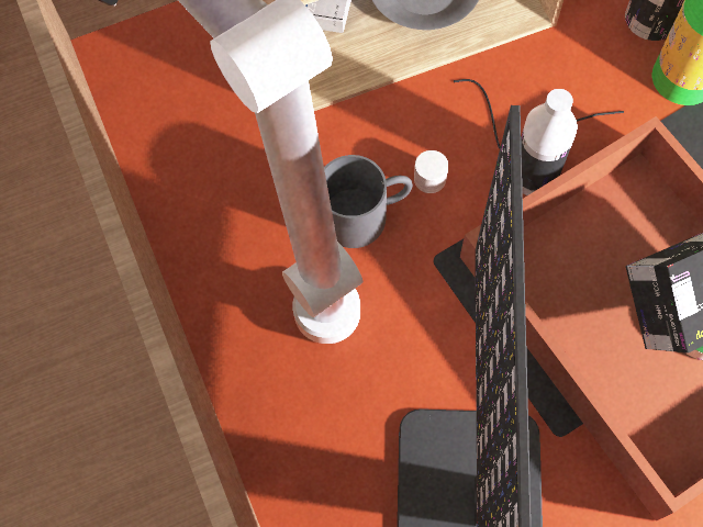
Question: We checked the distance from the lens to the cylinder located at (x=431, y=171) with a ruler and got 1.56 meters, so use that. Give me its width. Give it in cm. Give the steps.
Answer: Depth = 156.0 cm (as stated)
Edges: (414, 171), (446, 171)
Size in the image = 446 - 414 = 32 px
Focal length ≈ 1010 px
True size = depth * size in the image / focal length = 156.0 * 32 / 1010 = 4.9 cm
